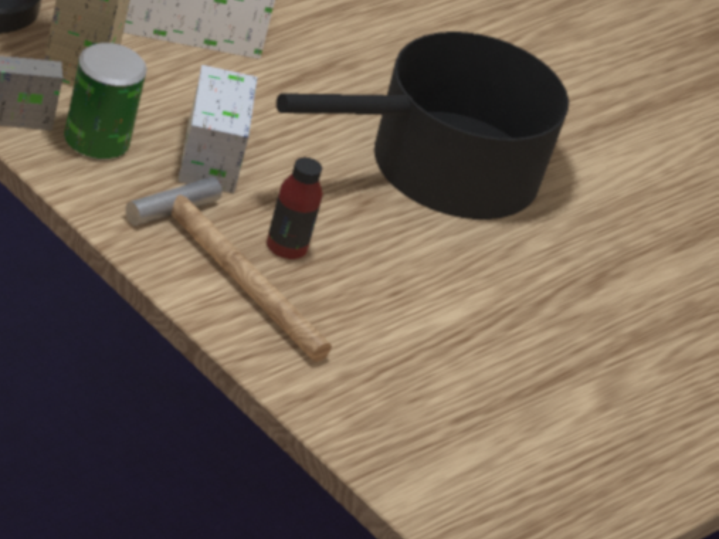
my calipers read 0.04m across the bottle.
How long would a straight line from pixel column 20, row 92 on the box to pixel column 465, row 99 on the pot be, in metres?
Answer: 0.5
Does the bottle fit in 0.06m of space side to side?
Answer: yes
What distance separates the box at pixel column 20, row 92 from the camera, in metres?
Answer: 2.93
